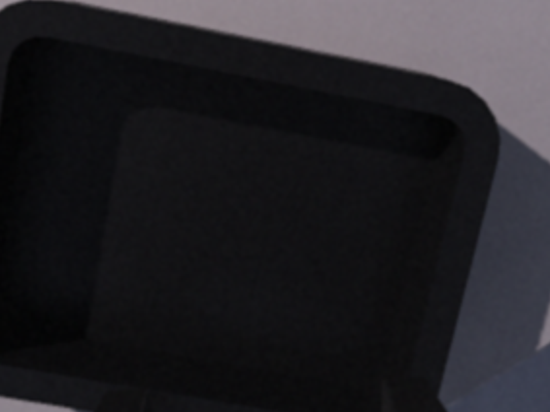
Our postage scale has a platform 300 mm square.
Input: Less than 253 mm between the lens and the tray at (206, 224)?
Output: Yes.
